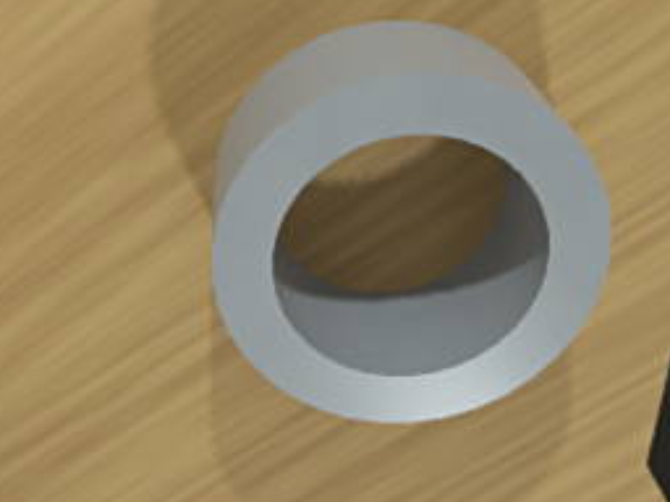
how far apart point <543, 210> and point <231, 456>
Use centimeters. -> 15.5 cm
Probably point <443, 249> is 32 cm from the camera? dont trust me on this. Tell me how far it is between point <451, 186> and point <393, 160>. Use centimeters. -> 2.1 cm
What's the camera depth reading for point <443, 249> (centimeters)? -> 33.3 cm
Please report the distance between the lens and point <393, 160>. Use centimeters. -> 31.6 cm
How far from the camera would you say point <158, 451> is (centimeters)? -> 36.2 cm
